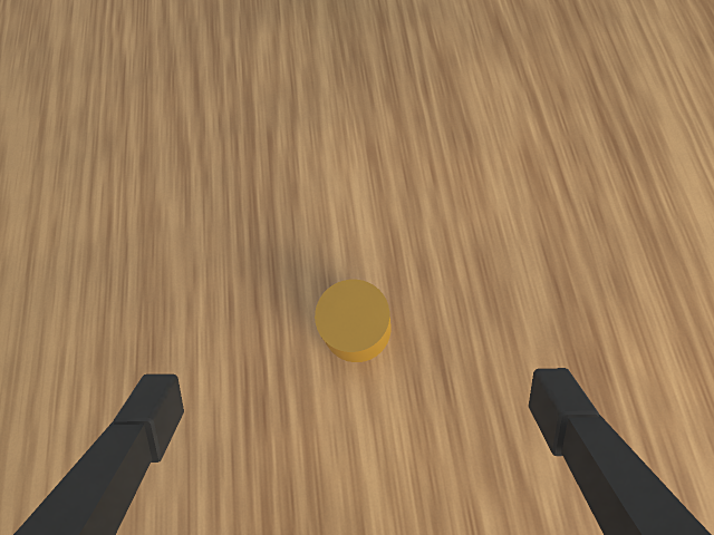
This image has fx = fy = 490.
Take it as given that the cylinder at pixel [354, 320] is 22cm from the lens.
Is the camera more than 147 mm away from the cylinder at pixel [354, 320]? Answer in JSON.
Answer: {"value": true}
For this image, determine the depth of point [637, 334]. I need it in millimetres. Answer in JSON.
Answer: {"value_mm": 233}
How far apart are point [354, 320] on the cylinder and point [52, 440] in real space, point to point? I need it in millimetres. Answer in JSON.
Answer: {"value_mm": 159}
